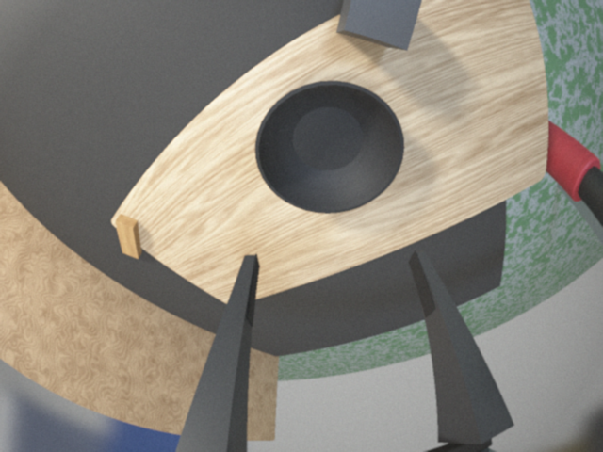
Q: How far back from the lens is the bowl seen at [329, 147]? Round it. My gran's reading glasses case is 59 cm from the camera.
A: 20 cm
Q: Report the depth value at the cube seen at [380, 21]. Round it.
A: 10 cm
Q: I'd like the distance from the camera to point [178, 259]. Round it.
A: 33 cm
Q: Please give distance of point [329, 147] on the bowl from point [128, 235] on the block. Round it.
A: 29 cm
